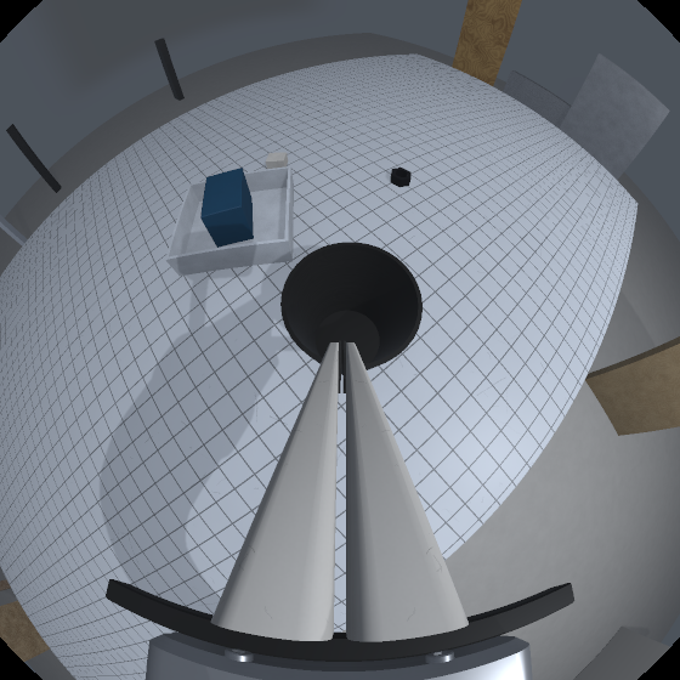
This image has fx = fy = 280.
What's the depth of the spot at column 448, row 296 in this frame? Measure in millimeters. 275 millimetres
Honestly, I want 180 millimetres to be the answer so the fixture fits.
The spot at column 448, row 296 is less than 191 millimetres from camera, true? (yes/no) no
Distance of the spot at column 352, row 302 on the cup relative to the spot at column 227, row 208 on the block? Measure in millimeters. 156 millimetres
